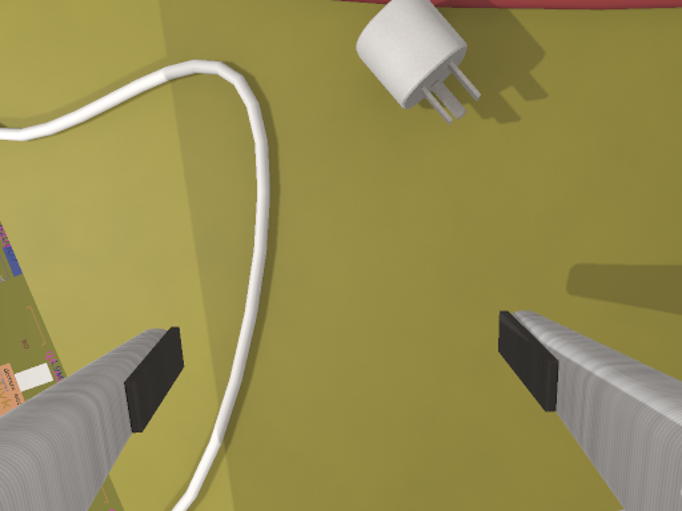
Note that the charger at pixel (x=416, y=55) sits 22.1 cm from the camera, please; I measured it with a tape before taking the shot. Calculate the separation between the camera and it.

22.1 cm

